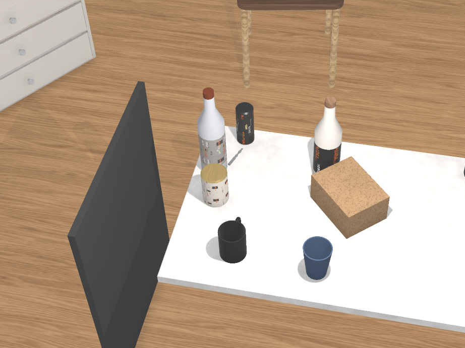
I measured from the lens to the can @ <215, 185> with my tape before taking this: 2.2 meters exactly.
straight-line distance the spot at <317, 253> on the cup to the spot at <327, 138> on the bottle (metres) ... 0.3
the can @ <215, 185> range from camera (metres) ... 2.2
